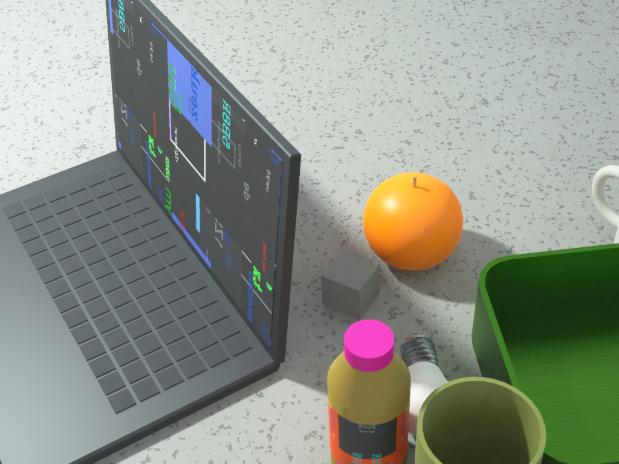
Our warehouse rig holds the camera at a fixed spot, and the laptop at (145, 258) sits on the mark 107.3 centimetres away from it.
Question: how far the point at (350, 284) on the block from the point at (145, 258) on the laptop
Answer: 25 centimetres

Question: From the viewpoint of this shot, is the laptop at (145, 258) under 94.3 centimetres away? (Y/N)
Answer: N

